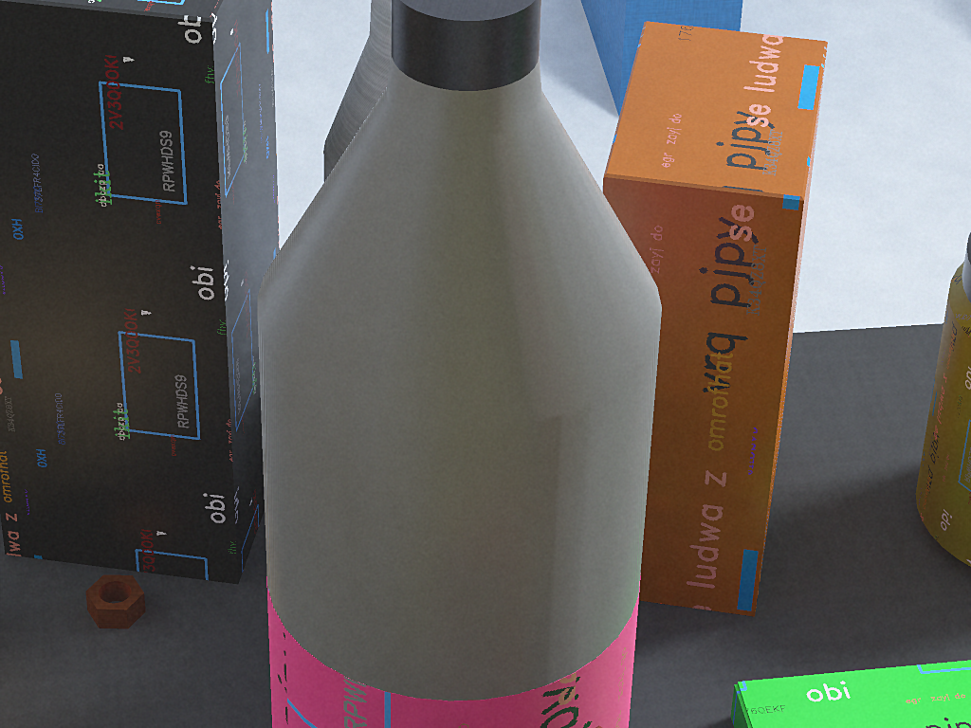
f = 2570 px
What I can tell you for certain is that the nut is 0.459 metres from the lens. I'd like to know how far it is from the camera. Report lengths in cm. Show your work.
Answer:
Depth = 45.9 cm (from the question)
So the depth is 45.9 cm.
